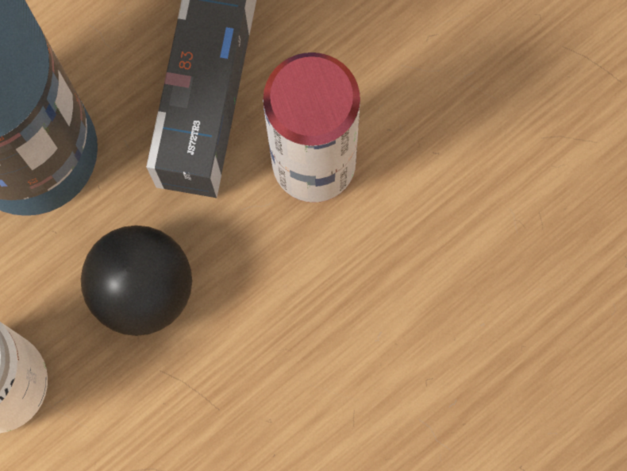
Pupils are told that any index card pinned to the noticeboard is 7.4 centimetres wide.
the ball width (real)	6.5 centimetres
